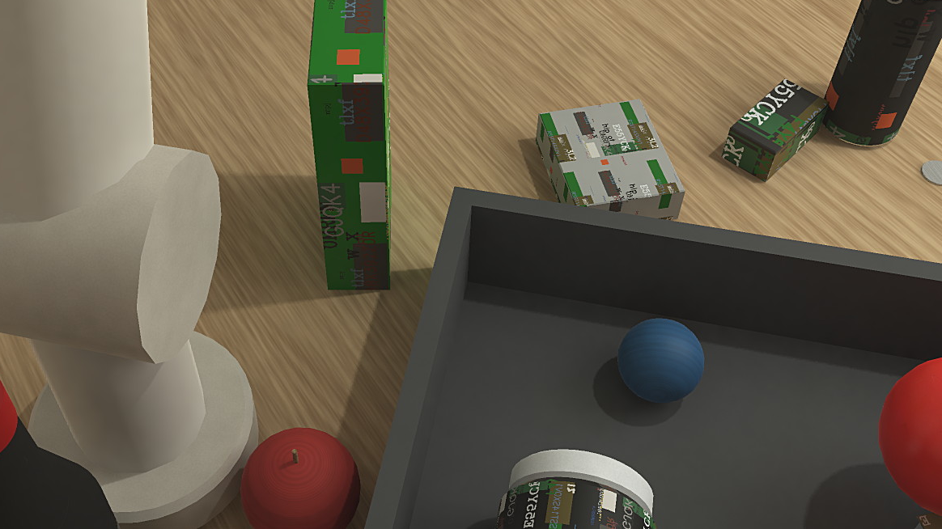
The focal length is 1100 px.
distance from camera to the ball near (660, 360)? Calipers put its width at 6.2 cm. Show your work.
Actual span ≈ 6.2 cm (given)
Edges: (617, 360), (703, 360)
Apparent span = 703 − 617 = 86 px
Distance = focal length × actual span / apparent span = 1100 × 6.2 / 86 = 79.3 cm
